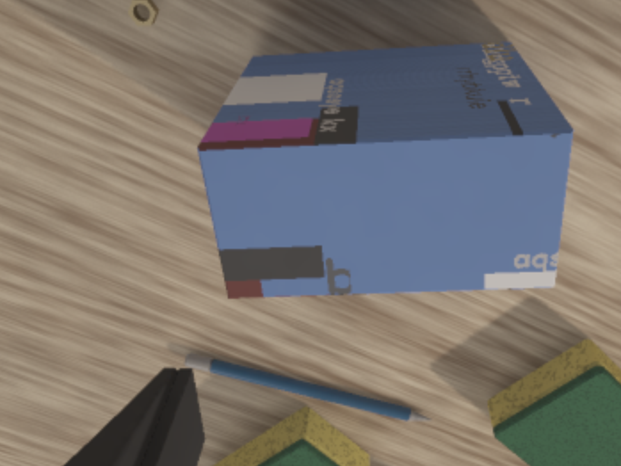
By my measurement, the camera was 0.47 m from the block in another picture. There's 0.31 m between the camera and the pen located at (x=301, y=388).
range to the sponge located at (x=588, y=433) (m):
0.29
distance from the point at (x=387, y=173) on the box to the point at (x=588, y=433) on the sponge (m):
0.2
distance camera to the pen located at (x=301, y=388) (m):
0.31
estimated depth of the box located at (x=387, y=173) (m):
0.16
